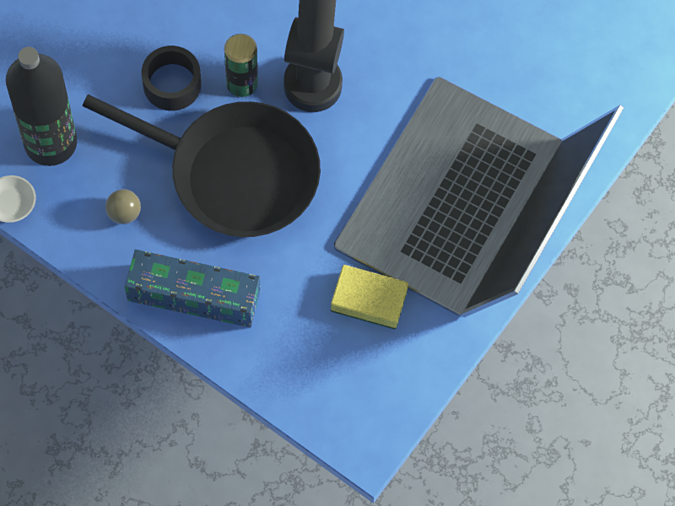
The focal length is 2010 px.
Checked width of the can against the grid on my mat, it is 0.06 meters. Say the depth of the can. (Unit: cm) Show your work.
Physical span = 6.0 cm, as given
Edges: (225, 65), (257, 64)
Span in pixels = √((257 − 225)² + (65 − 64)²) = 32 px
Depth = focal length × physical span / span in pixels = 2010 × 6.0 / 32 = 376.9 cm
